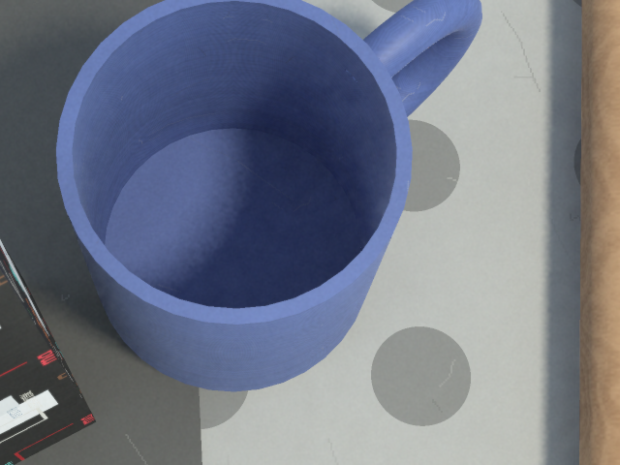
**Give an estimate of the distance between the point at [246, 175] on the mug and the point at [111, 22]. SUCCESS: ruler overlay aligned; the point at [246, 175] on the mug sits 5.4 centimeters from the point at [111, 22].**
5.4 centimeters

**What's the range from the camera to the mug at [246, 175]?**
34.6 centimeters

